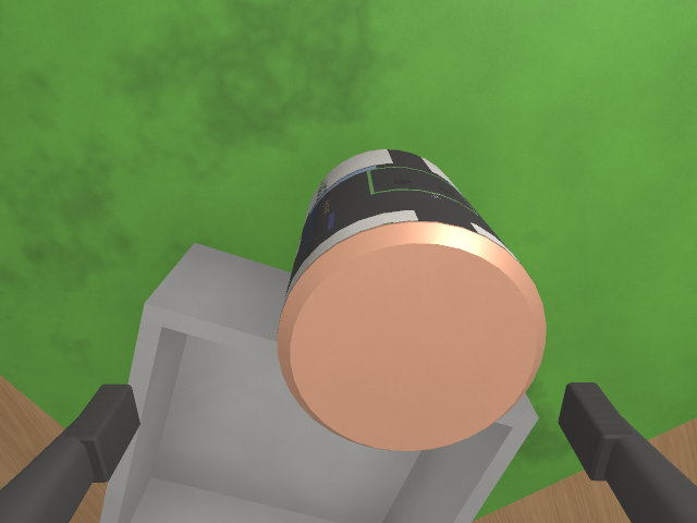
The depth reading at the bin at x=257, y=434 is 27 cm.
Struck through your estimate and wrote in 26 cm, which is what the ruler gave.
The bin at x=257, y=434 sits 26 cm from the camera.
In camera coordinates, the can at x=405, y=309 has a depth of 11 cm.
